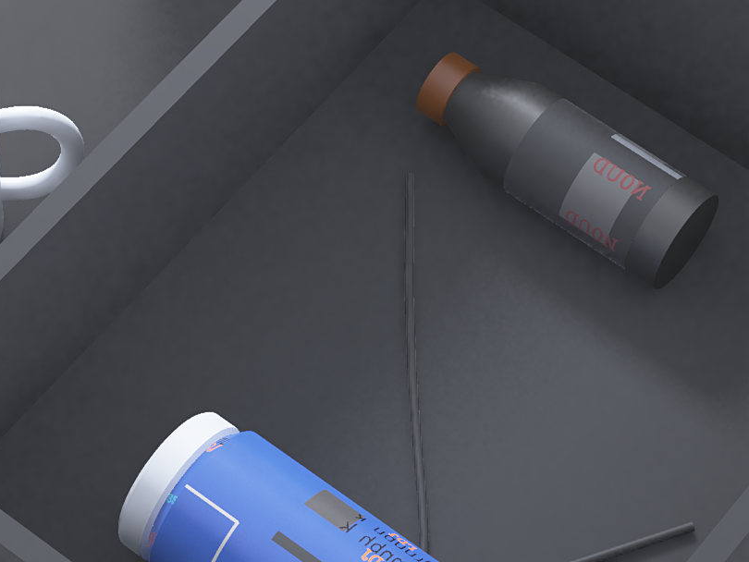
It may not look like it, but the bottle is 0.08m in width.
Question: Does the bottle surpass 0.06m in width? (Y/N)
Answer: Y.

